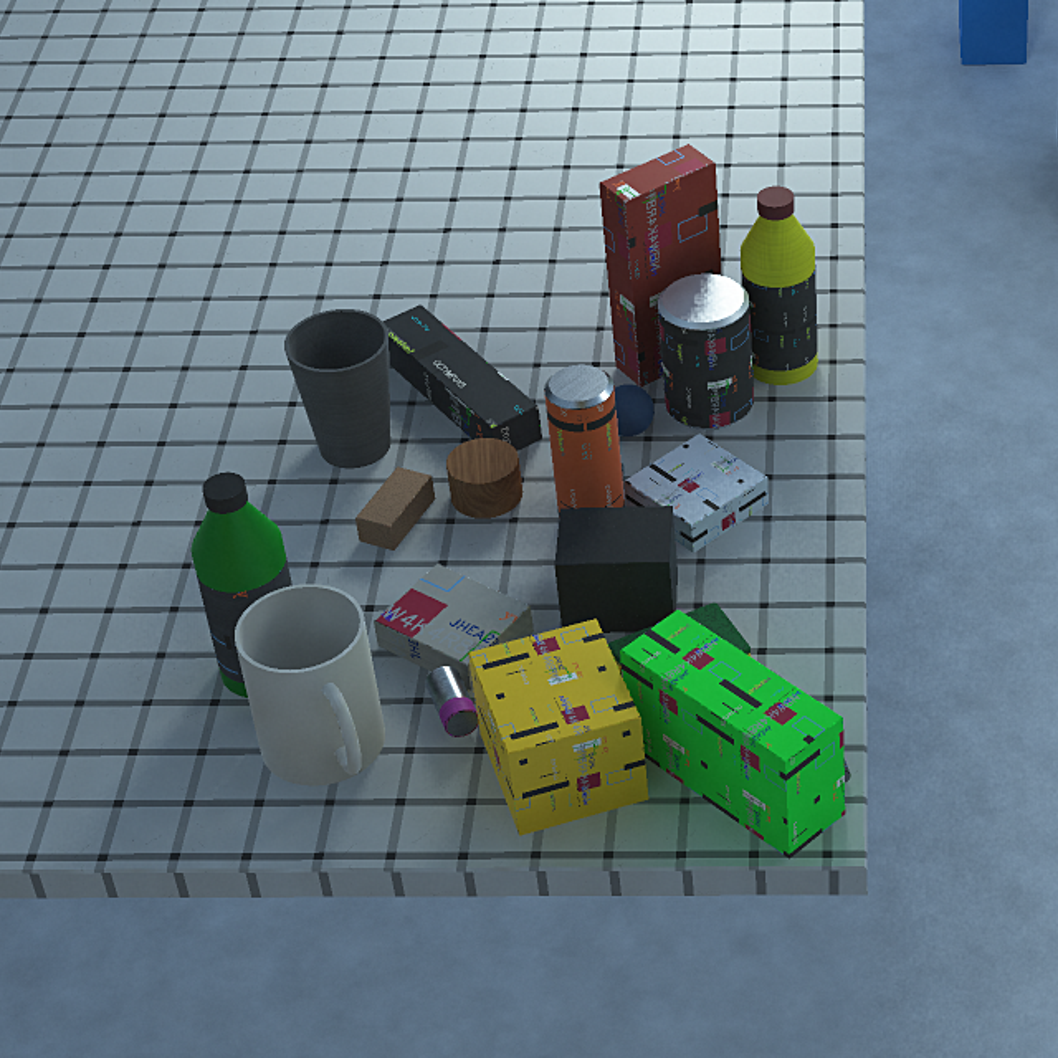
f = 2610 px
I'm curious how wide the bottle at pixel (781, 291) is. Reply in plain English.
0.06 m, roughly.

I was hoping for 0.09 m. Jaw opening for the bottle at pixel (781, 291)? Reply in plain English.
That'd be about 0.06 m.

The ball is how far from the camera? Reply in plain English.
2.12 m from the camera.

